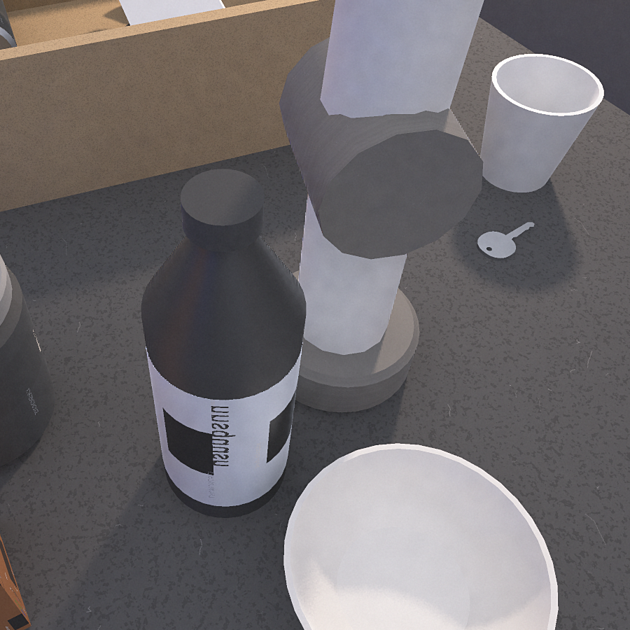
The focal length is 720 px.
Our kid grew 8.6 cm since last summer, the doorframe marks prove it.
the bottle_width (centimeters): 6.5
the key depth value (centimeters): 51.4
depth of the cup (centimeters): 50.2
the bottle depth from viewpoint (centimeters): 27.8
